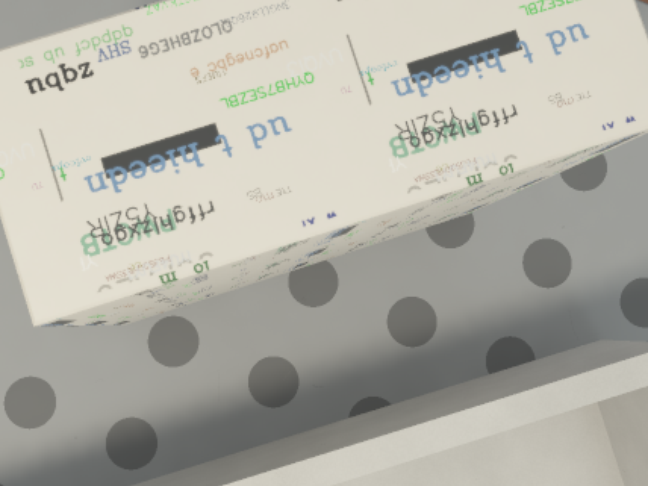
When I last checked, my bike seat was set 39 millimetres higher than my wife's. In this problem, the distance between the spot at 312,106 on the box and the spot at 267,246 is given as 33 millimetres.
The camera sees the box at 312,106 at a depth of 228 millimetres.
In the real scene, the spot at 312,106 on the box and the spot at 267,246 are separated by 33 millimetres, point to point.
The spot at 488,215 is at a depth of 441 millimetres.
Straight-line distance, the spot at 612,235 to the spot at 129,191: 278 millimetres.
